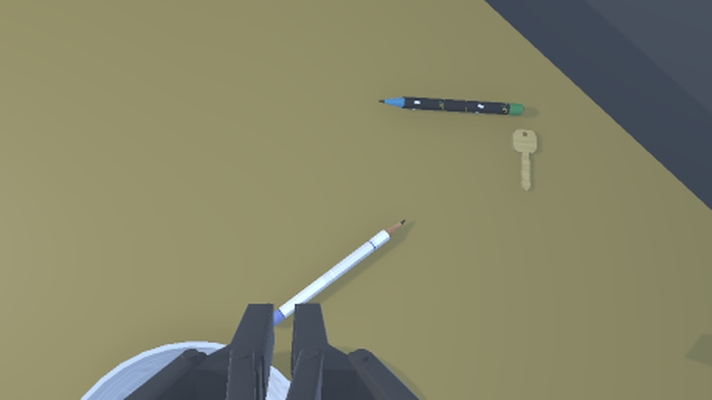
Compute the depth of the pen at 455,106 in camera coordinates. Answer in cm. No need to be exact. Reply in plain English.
About 35 centimetres from the camera.
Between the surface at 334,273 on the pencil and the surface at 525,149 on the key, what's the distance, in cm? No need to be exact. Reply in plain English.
About 18 centimetres apart.
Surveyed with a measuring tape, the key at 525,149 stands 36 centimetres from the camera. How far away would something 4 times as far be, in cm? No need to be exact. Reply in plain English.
That would be 144 centimetres.
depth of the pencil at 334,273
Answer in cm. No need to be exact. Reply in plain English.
It's 31 centimetres away.
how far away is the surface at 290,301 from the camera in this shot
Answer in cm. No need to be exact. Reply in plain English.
30 centimetres.
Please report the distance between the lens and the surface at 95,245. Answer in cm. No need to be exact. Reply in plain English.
28 centimetres.
